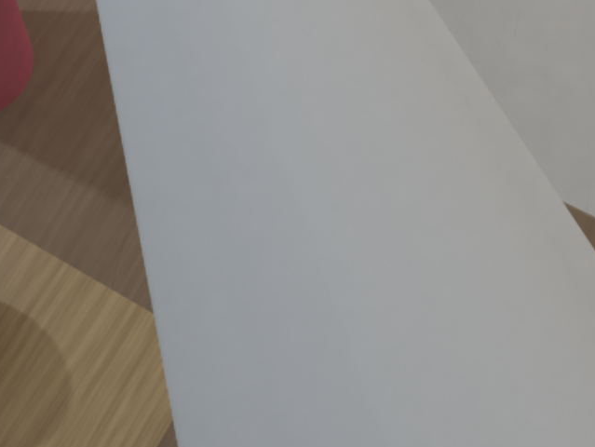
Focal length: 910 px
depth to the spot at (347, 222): 136 millimetres
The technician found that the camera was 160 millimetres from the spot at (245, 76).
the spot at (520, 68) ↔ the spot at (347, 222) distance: 1288 millimetres
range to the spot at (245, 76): 160 millimetres
